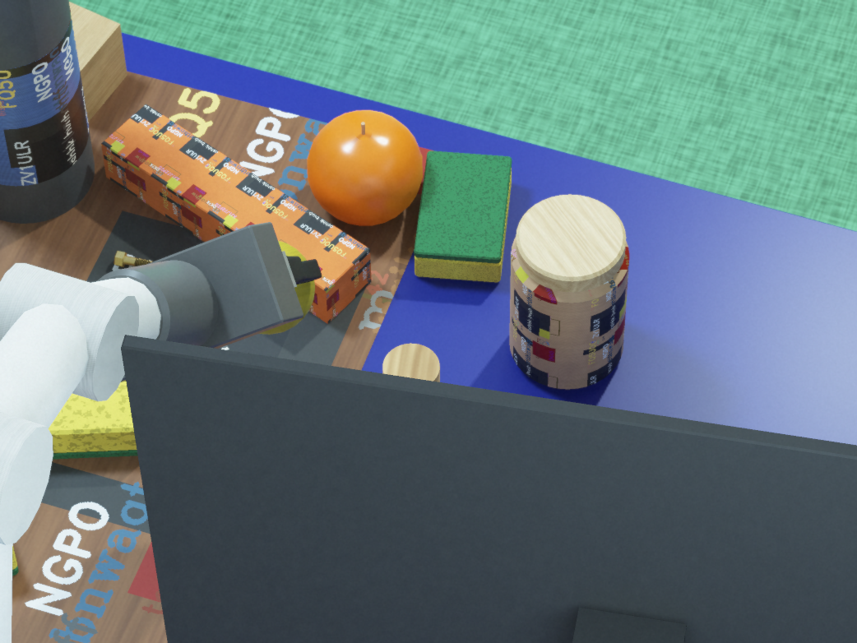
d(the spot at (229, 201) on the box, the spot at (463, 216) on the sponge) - 15 cm
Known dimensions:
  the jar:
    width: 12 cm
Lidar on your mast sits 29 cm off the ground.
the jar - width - 12 cm
